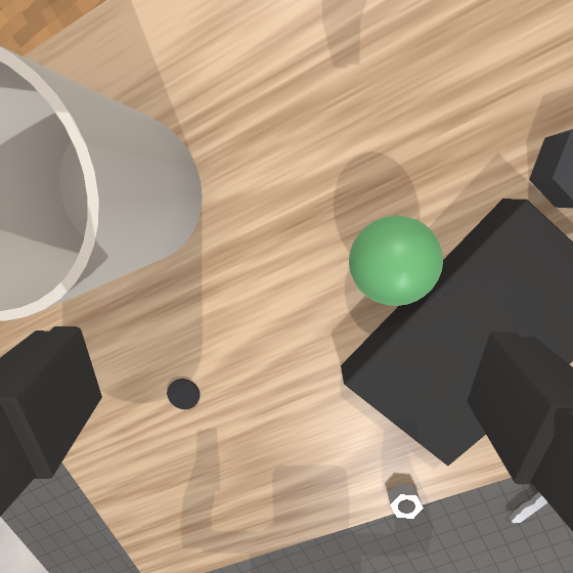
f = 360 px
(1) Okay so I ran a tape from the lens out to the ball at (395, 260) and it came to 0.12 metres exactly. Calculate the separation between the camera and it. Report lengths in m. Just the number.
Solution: 0.12
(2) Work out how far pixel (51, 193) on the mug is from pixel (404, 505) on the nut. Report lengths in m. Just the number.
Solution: 0.221
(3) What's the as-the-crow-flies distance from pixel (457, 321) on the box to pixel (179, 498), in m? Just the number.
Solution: 0.171
